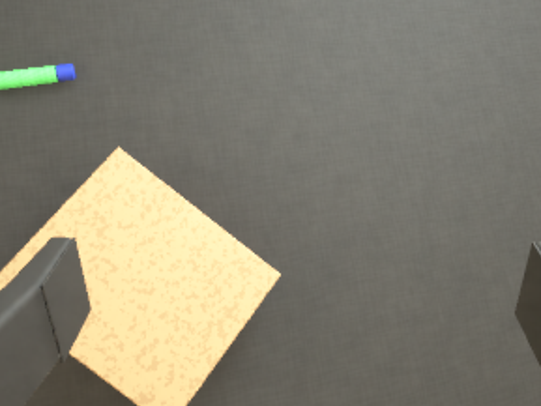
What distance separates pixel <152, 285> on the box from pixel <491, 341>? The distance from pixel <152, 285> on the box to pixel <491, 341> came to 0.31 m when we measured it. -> 0.31 m
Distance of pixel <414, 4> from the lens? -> 0.535 m
